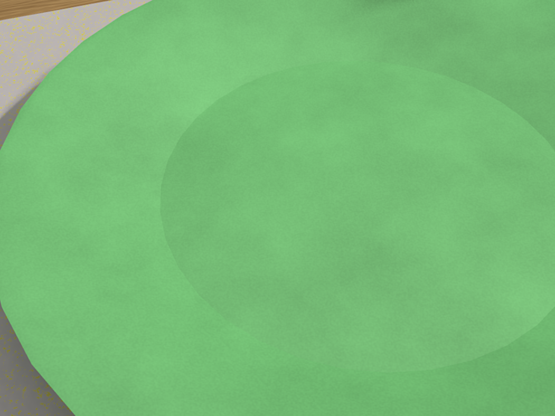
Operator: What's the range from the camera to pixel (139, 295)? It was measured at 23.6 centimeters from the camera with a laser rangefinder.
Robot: 23.6 centimeters.
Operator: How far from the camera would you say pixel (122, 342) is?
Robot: 22 centimeters.
